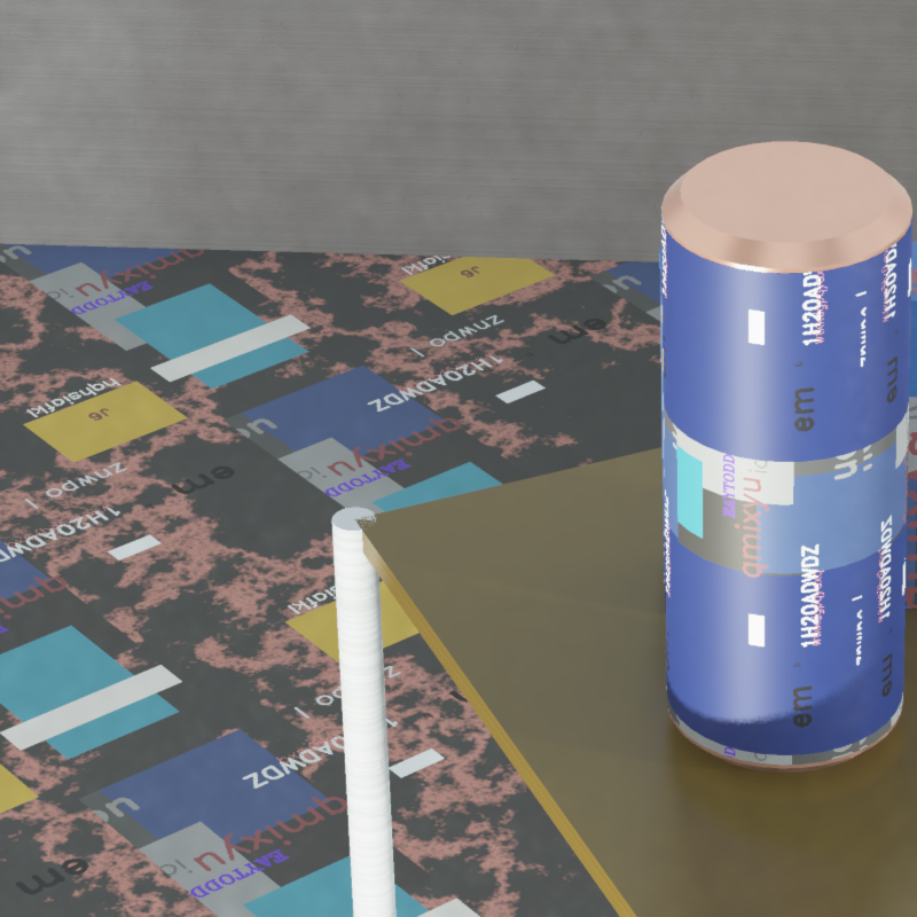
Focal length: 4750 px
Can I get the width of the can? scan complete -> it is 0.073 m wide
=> 0.073 m
